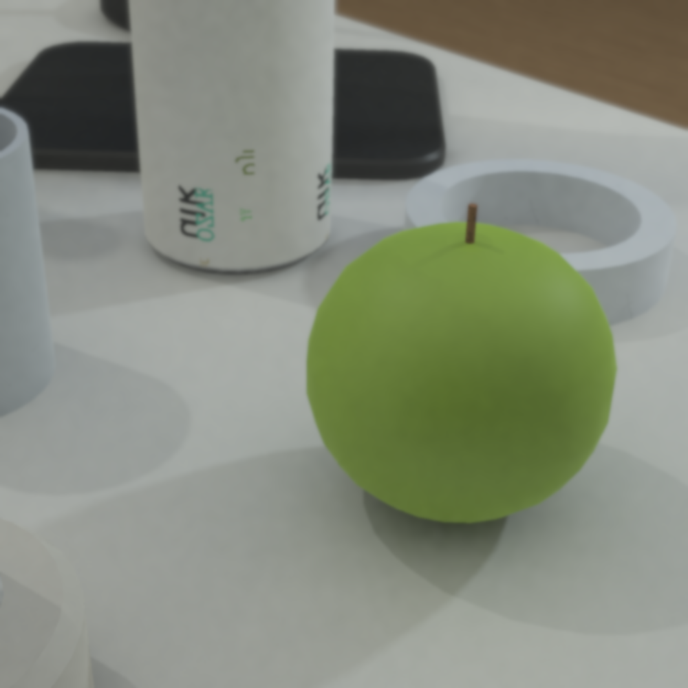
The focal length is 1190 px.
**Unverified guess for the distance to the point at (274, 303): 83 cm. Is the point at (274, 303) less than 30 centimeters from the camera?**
no

